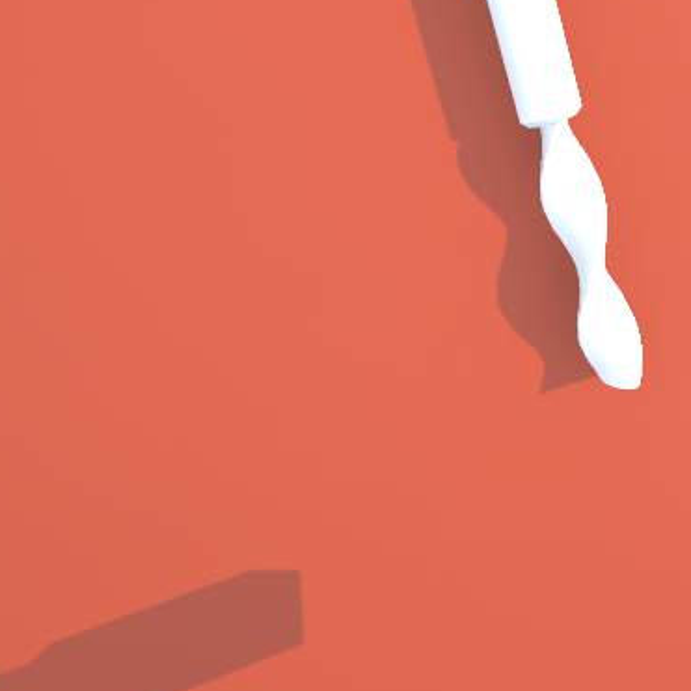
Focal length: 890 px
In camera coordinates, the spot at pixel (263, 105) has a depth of 14.5 centimeters.
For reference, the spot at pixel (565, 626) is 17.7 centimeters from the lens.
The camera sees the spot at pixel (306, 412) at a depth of 16.2 centimeters.
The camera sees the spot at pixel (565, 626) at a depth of 17.7 centimeters.
